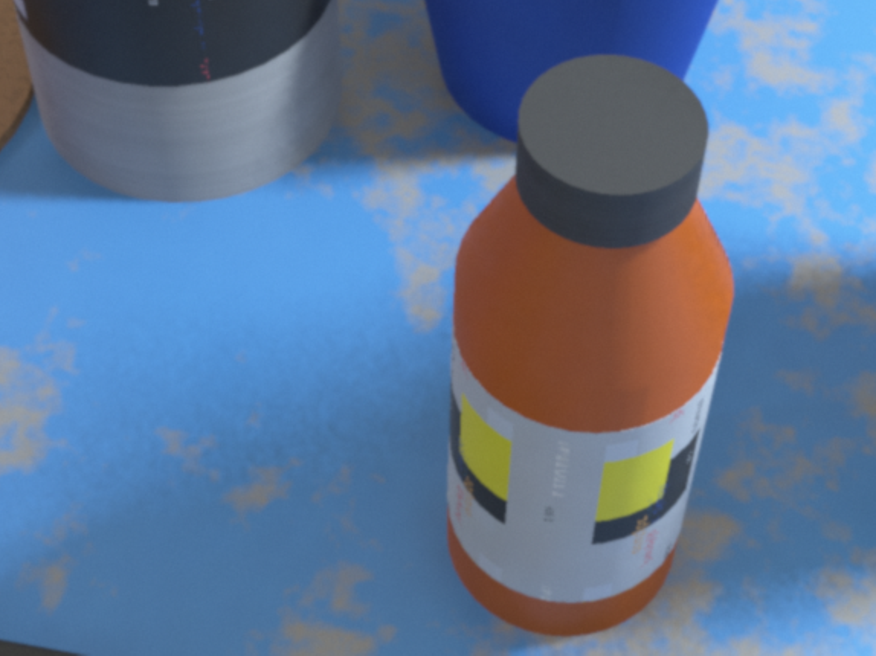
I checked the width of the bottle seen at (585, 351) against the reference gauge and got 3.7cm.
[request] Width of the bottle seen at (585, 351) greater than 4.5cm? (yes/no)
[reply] No.
